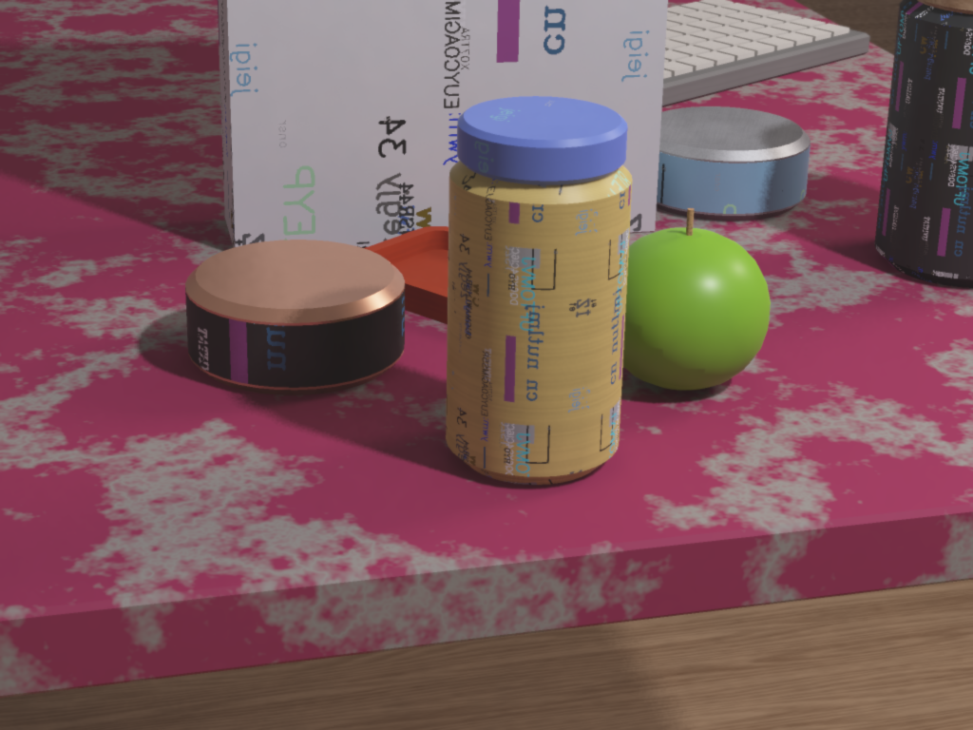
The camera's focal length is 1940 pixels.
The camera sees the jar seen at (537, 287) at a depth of 0.63 m.
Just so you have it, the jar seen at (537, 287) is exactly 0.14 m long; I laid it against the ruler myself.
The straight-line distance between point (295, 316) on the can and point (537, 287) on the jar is 0.13 m.
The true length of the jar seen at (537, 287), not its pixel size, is 0.14 m.
